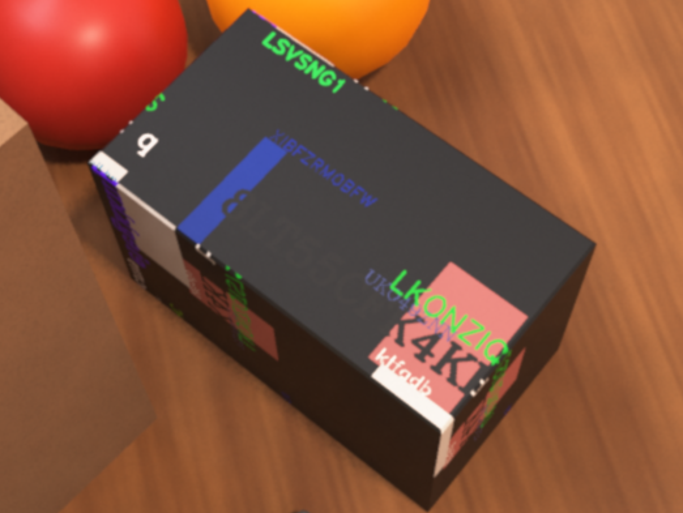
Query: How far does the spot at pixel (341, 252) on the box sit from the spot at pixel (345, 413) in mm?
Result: 51
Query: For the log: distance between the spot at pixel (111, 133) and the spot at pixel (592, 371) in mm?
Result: 165
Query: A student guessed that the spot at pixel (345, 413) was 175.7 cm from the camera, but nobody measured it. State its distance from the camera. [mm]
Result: 358
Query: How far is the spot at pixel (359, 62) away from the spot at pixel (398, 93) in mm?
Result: 37
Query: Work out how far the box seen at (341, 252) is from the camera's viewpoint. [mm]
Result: 333
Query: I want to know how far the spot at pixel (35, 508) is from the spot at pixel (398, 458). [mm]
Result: 103
